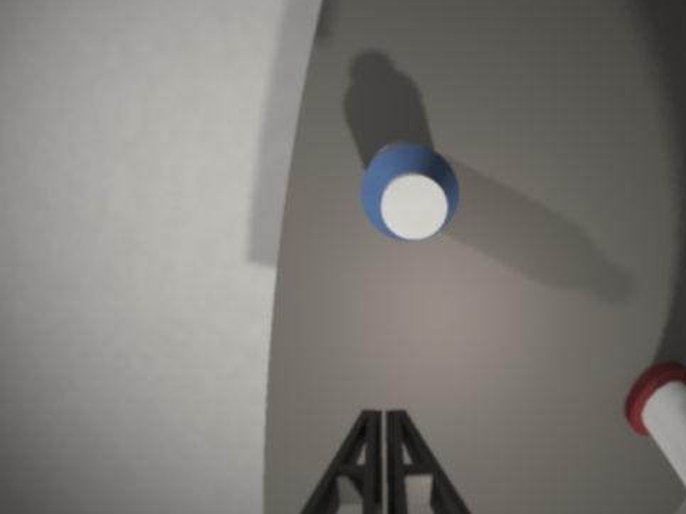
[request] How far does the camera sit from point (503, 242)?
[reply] 0.32 m
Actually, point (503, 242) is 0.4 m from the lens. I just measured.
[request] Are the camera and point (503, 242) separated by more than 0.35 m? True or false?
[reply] true
